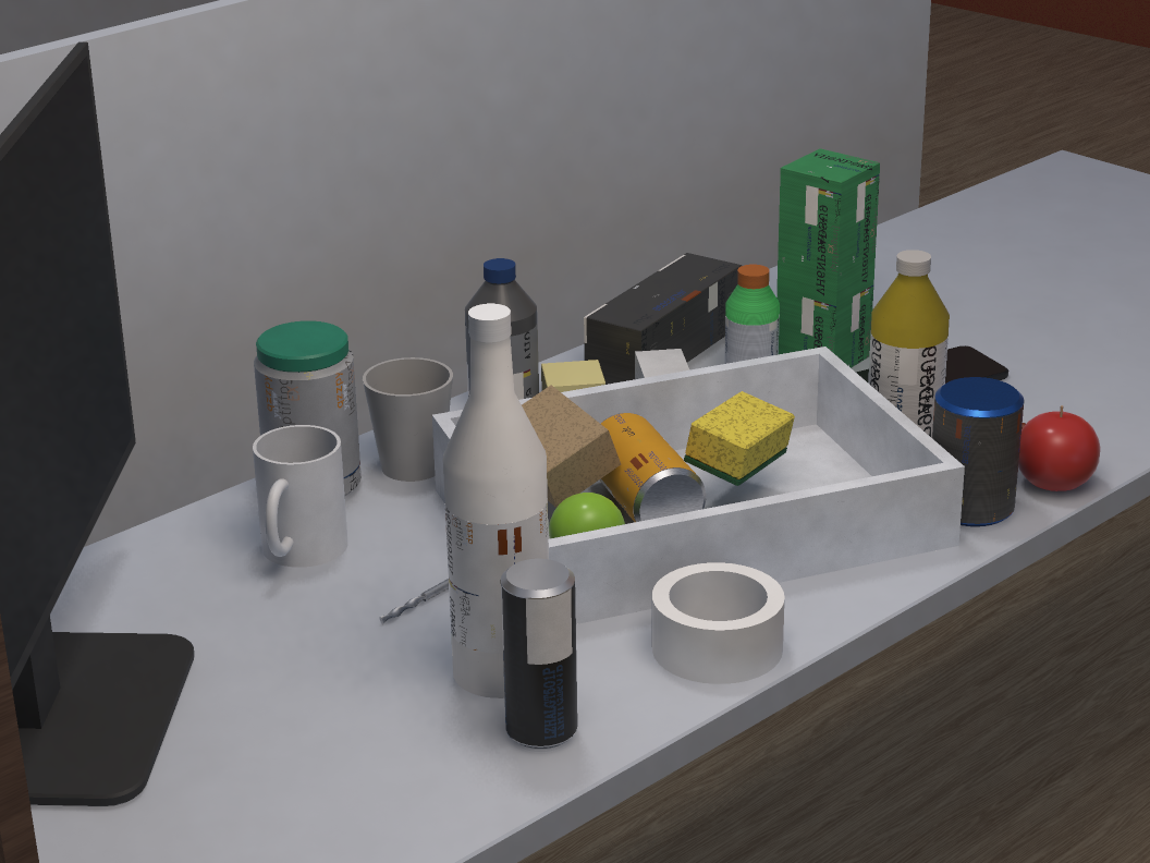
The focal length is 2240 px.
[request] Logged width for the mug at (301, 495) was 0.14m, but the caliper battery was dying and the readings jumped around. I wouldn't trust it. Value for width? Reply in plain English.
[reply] The width across the mug at (301, 495) works out to 0.07m.
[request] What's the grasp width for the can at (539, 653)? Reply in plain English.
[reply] Measured across, the can at (539, 653) comes to 0.05m.
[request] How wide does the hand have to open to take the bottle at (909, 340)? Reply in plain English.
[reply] Edge to edge, the bottle at (909, 340) spans 0.07m.
